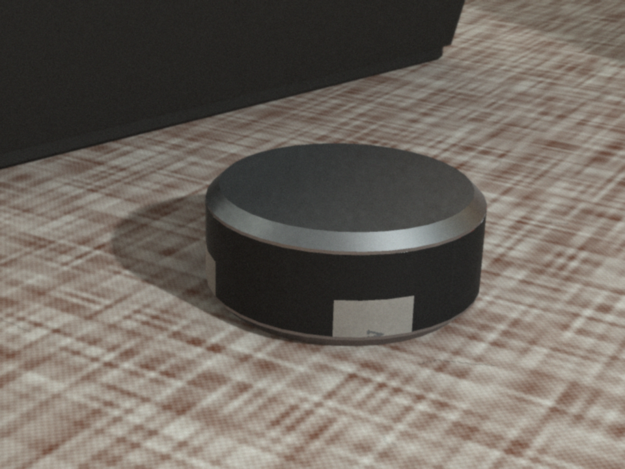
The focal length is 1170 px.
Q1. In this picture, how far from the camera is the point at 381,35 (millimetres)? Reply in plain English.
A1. The camera sees the point at 381,35 at a depth of 588 mm.

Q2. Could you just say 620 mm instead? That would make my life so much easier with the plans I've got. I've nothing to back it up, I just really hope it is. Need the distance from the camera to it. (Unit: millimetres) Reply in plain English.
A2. The camera sees the point at 381,35 at a depth of 588 mm.

